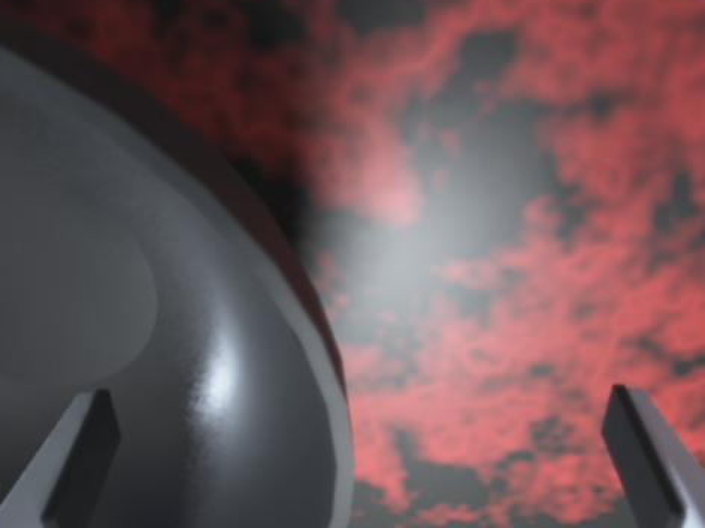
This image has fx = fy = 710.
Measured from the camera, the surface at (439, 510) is 20.7 cm away.
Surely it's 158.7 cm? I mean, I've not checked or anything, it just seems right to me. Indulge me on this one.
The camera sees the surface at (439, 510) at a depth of 20.7 cm.
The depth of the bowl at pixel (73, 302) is 16.6 cm.
